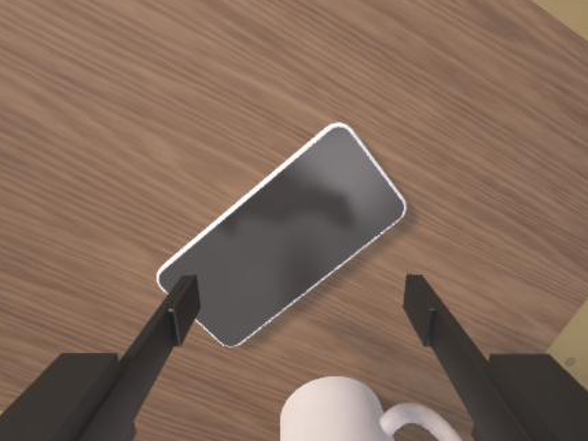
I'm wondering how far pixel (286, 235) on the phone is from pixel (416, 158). The distance is about 8.8 centimeters.
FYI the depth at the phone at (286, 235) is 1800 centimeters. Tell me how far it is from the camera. 1800 centimeters can't be right. It looks like about 16.5 centimeters.
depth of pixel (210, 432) Close to 21.1 centimeters.
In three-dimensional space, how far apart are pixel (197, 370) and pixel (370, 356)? approx 11.6 centimeters
